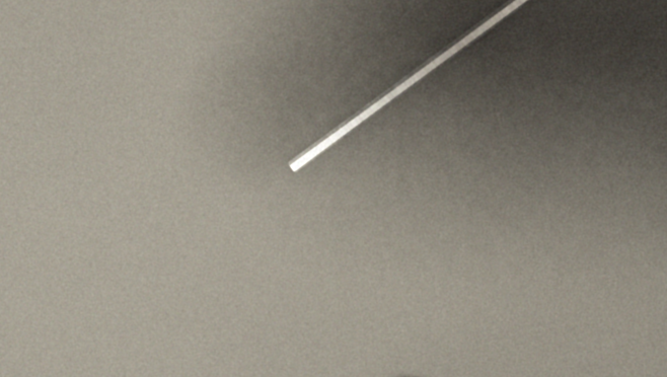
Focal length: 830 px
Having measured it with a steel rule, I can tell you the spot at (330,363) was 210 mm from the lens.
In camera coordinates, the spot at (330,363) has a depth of 210 mm.
